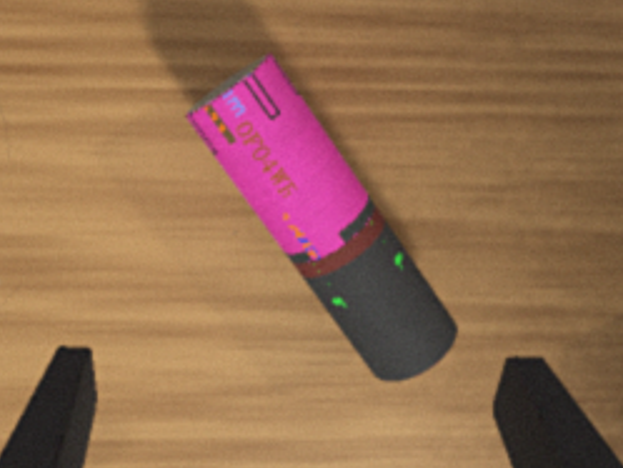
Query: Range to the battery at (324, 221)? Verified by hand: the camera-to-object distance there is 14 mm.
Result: I think there's been a mix-up: it looks like 13.5 centimetres, not 14 mm.
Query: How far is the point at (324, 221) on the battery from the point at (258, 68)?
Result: Around 3.2 centimetres.
